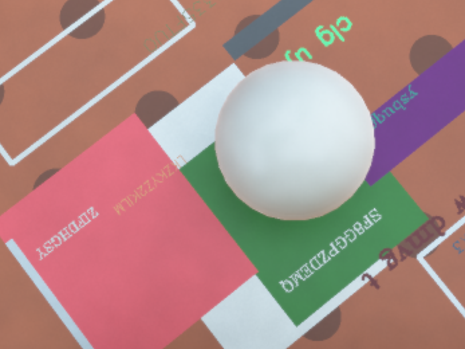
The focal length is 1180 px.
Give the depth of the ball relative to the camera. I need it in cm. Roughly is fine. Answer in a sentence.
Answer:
I'd estimate 39 cm.
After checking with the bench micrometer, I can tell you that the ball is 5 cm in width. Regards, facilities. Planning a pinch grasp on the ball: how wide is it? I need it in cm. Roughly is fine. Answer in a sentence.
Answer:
No need to estimate: it's 5 cm.
